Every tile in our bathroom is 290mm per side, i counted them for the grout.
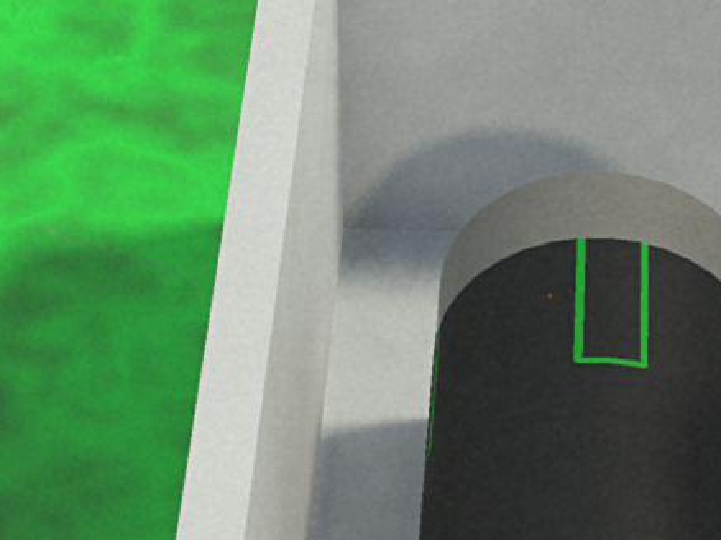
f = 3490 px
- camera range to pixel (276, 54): 483mm.
